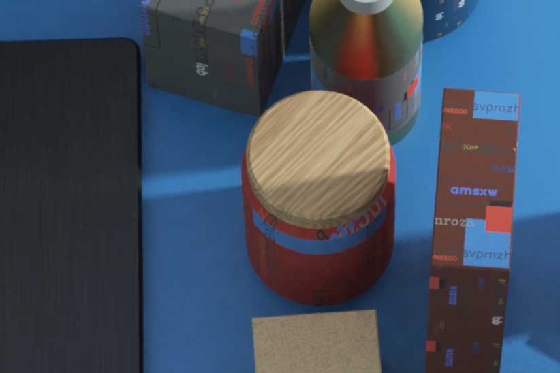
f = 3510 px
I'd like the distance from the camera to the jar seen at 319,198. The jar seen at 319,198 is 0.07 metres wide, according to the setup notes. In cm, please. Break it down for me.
True size ~ 7.0 cm (given)
Endpoints: (242, 198), (395, 198)
Apparent size = 395 - 242 = 153 px
Distance from the camera = focal length * true size / apparent size = 3510 * 7.0 / 153 = 160.6 cm
